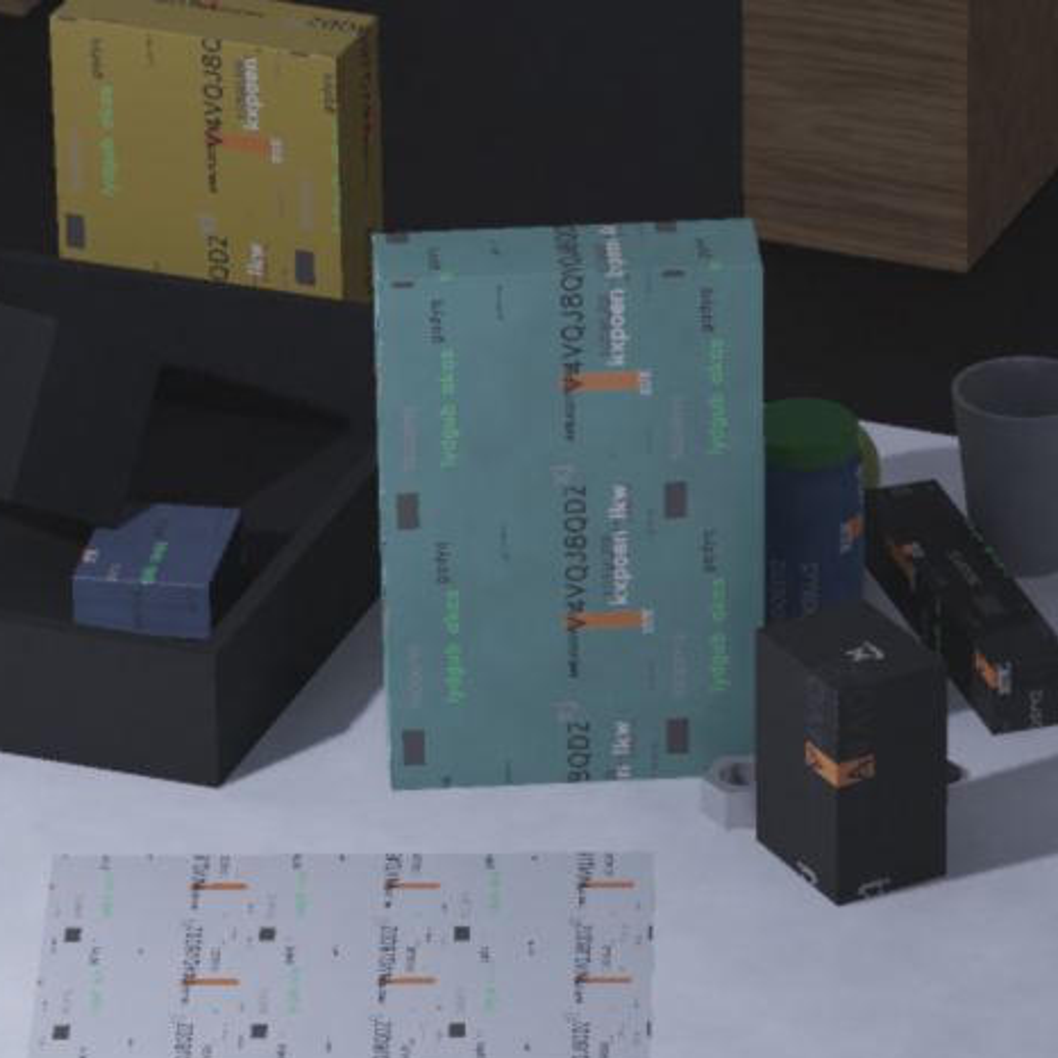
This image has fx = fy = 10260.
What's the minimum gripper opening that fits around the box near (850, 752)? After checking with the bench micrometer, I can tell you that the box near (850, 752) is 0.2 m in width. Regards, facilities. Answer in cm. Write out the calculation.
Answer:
True size ≈ 20.0 cm (given)
Answer: 20.0 cm
